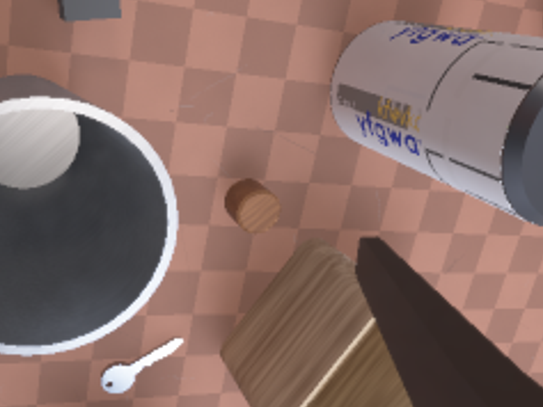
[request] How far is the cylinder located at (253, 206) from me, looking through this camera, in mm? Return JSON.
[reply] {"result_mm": 295}
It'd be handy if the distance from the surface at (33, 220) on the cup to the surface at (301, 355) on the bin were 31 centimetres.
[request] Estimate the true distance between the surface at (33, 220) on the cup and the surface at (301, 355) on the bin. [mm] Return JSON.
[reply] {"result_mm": 146}
